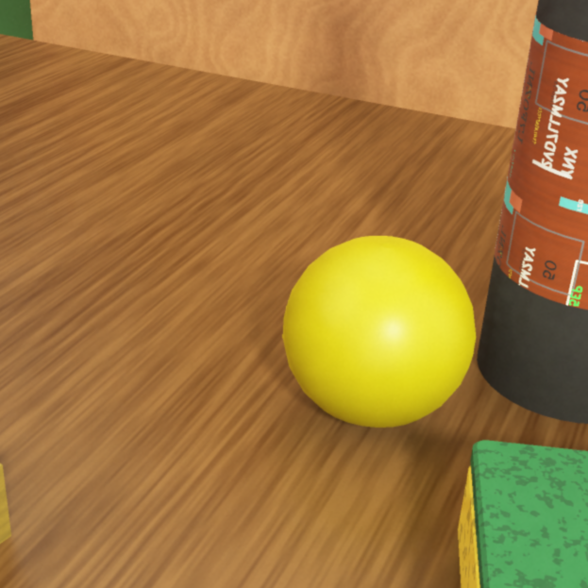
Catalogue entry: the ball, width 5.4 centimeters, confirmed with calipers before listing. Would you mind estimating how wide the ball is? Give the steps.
Real size: about 5.4 cm (given)
No estimate is needed, so the answer is 5.4 cm.
